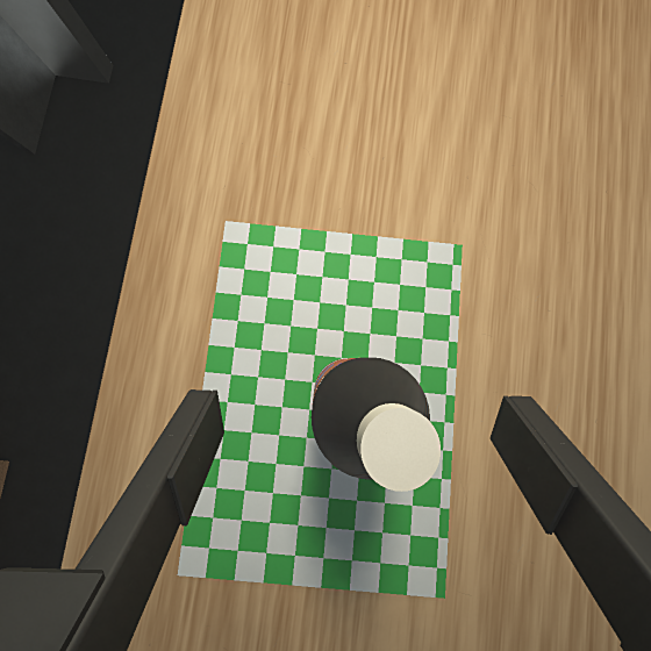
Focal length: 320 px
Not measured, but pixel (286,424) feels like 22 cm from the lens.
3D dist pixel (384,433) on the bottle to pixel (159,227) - 35 cm
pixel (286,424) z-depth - 33 cm
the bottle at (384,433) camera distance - 12 cm
